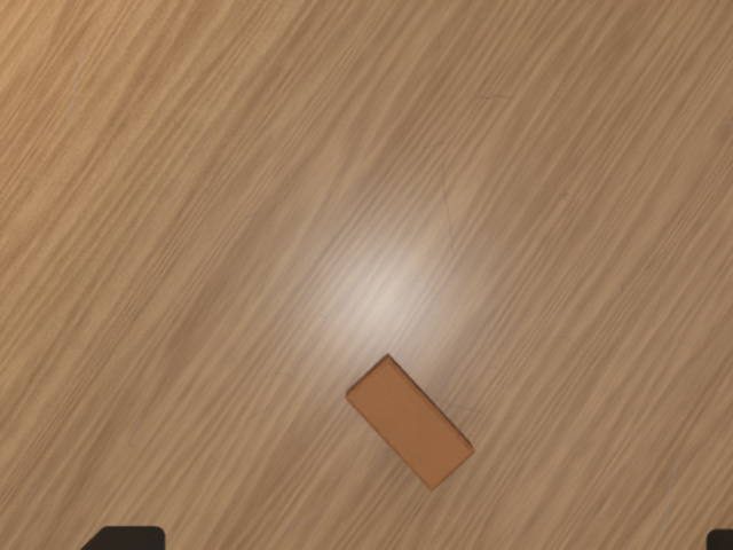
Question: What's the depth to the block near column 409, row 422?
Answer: 19.3 cm

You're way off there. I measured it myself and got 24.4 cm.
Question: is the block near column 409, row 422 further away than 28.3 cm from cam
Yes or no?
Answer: no

